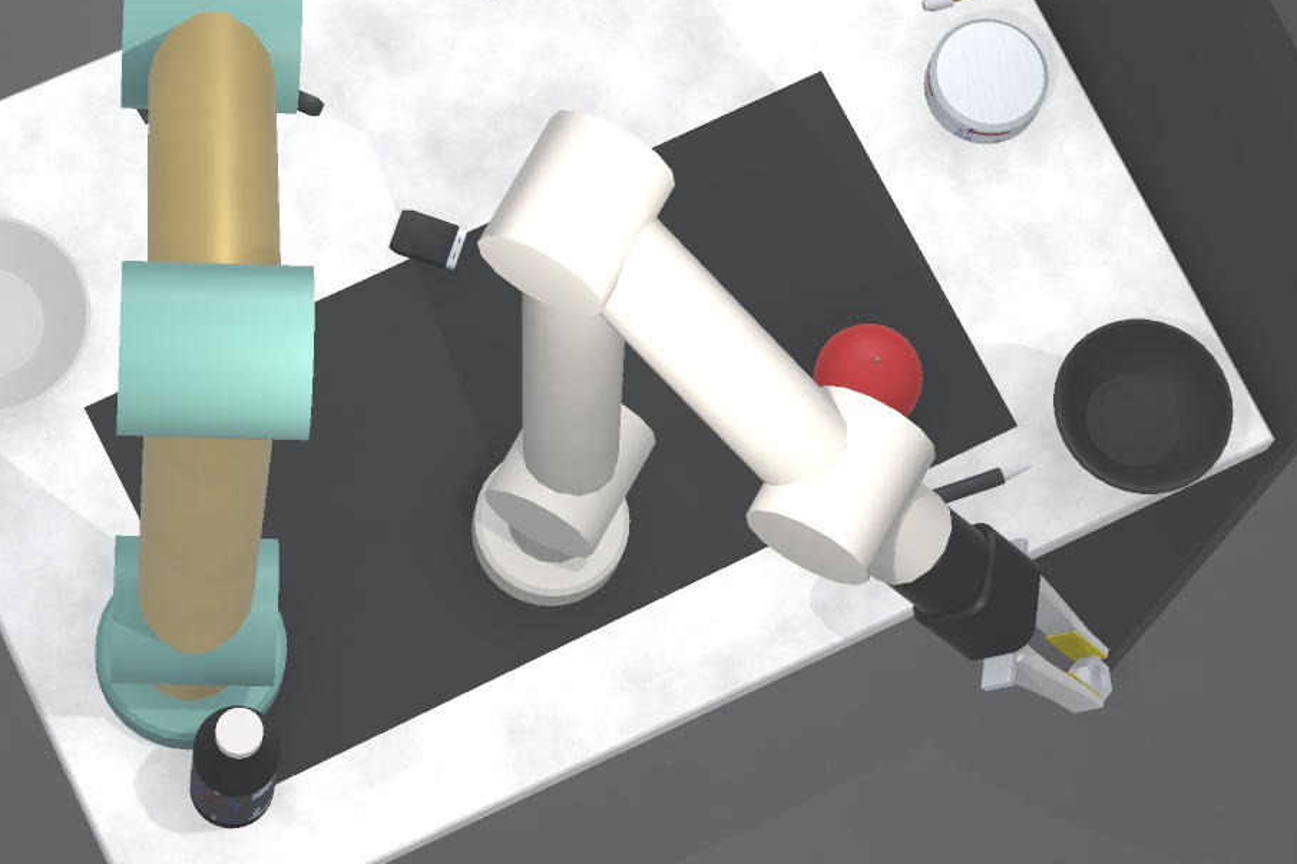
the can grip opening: 8 cm
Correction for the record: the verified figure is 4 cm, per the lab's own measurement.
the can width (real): 4 cm
